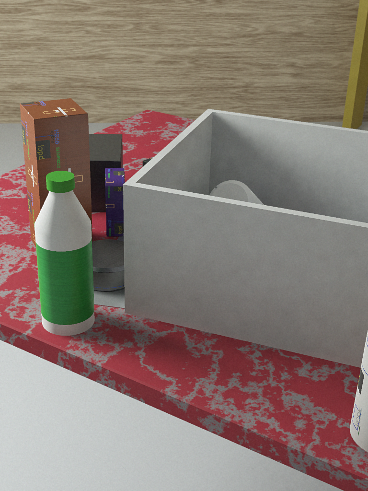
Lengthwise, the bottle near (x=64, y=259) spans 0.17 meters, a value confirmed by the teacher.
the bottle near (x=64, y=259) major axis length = 0.17 meters
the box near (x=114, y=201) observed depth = 0.9 meters
